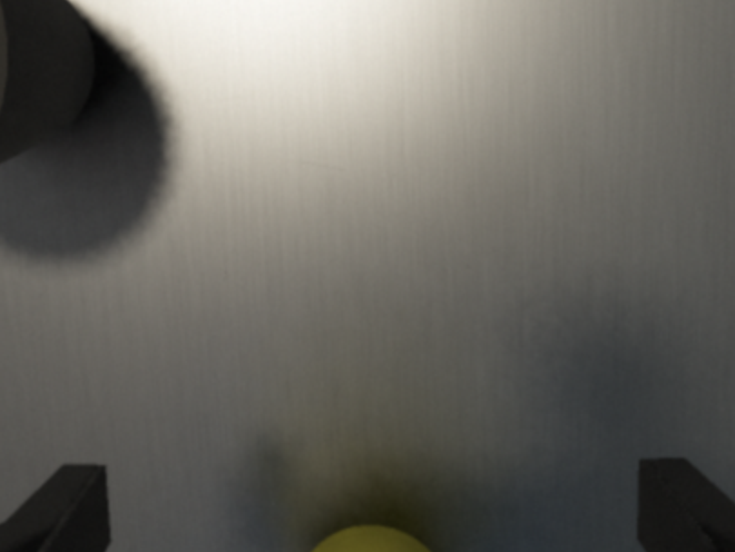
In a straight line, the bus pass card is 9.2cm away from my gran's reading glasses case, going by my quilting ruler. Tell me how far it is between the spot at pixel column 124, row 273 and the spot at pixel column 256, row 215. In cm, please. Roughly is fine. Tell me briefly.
Looks like 5cm.

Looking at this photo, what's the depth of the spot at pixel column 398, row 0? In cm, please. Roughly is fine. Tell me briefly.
Looks like 22cm.

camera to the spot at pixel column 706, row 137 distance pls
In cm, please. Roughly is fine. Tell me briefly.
About 23cm from the camera.

